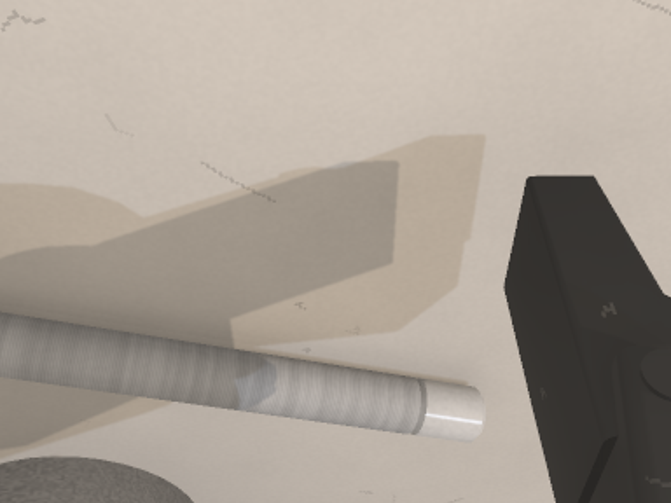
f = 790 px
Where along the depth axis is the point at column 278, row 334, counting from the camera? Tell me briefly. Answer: Somewhere near 0.117 meters.
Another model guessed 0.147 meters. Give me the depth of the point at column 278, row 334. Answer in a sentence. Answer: It's 0.117 meters away.
